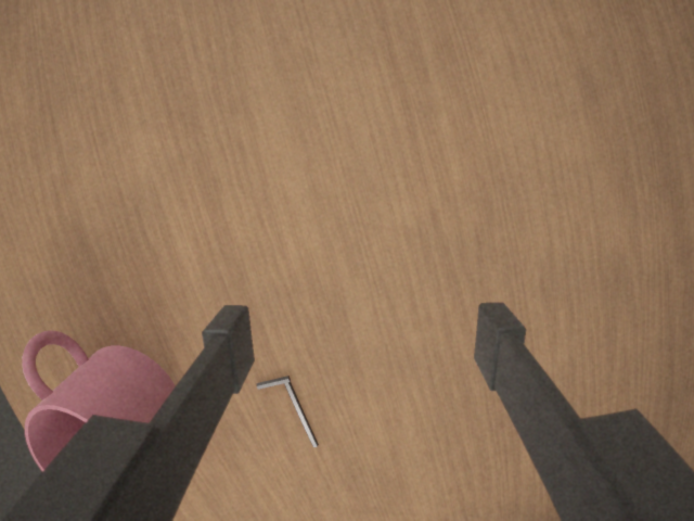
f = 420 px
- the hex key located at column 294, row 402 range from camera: 28 centimeters.
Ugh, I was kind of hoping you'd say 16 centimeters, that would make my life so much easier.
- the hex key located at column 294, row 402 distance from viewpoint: 28 centimeters.
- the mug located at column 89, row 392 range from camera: 22 centimeters.
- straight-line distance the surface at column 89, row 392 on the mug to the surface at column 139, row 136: 17 centimeters.
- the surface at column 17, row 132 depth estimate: 24 centimeters.
